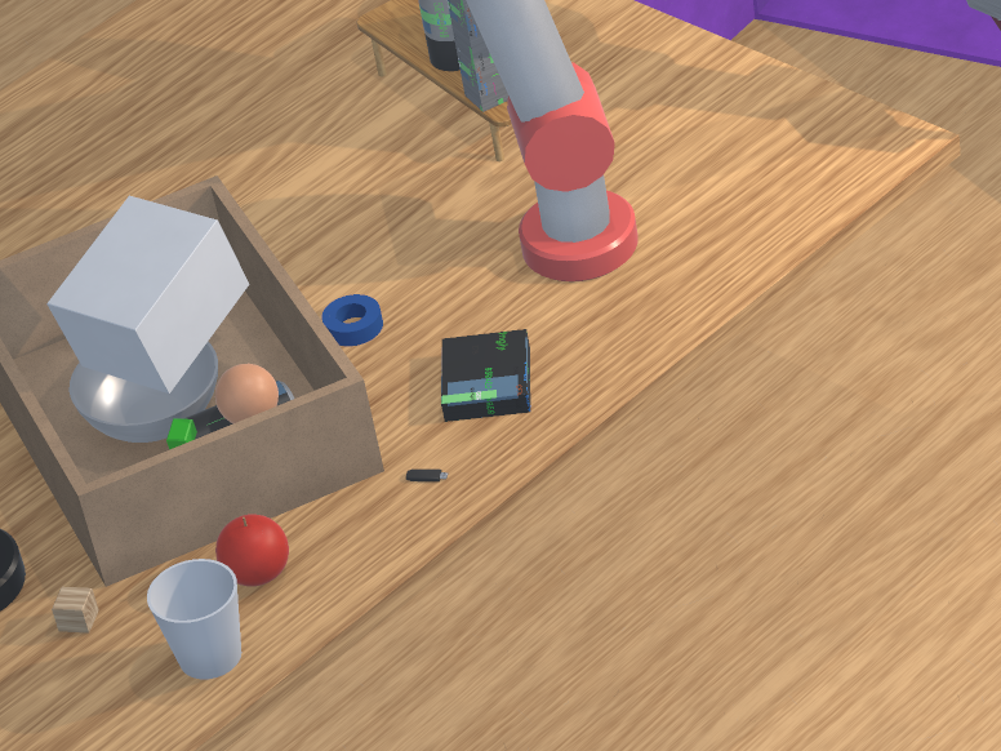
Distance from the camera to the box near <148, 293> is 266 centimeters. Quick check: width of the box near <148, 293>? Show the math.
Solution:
Depth ≈ 266.0 cm, as given
Edge pixels: (89, 248), (209, 337)
Size in pixels = √((209 − 89)² + (337 − 248)²) = 149 px
Focal length ≈ 3510 px
True size = depth × size in pixels ÷ focal length = 266.0 × 149 ÷ 3510 = 11.3 cm
